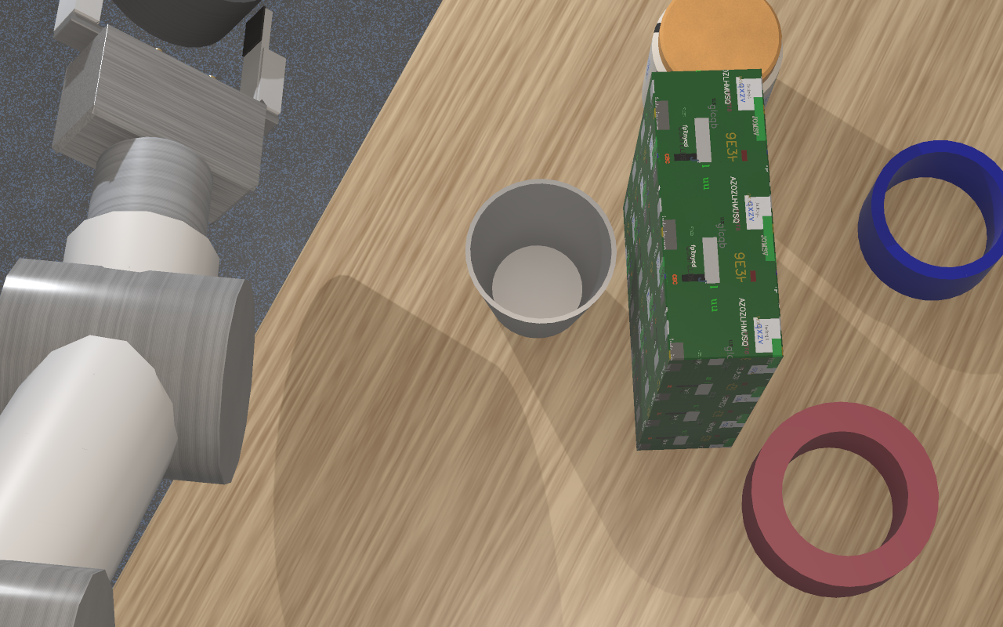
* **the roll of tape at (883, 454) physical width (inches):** 5
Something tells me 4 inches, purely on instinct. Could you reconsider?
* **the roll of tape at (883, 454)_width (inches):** 5
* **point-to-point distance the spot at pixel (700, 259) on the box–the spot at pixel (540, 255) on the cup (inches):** 10
